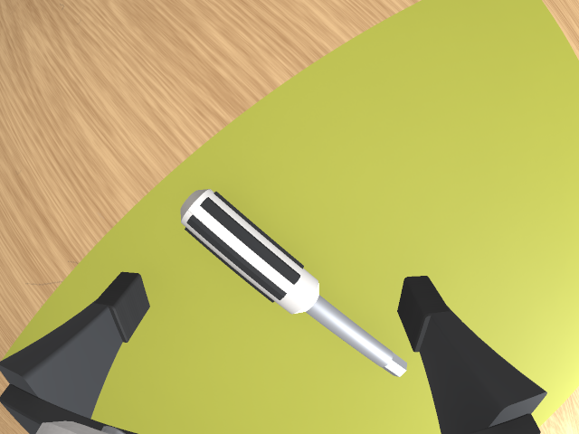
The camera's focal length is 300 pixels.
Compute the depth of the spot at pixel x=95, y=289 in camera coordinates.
approximately 10.5 centimetres

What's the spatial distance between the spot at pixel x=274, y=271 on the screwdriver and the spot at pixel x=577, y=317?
approximately 18.5 centimetres

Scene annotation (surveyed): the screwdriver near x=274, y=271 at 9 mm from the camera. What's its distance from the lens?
Roughly 9 centimetres. The 9 mm figure must have the wrong number or unit.

